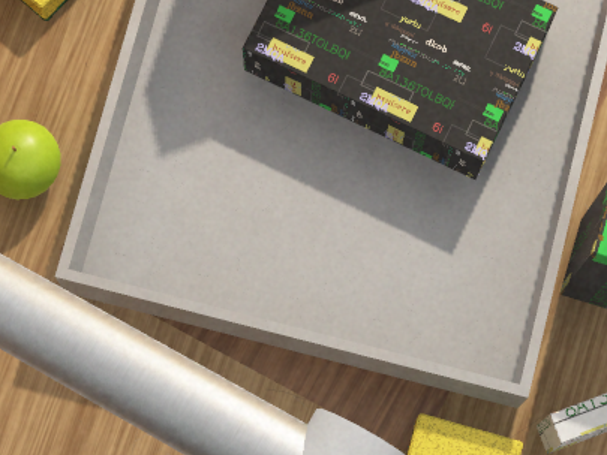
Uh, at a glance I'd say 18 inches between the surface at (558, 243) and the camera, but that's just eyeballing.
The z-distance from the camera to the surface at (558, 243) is 62 inches.
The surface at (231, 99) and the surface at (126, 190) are 5 inches apart.
